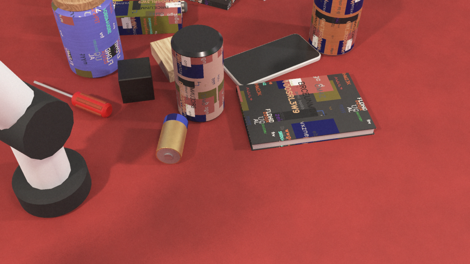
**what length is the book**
17.3 centimeters

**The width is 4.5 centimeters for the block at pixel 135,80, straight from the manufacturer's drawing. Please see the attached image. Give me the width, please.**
4.5 centimeters

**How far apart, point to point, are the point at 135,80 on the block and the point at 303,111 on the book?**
23.2 centimeters

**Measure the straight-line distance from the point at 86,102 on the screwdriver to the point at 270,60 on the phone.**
27.9 centimeters

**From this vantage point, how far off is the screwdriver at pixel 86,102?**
69.2 centimeters

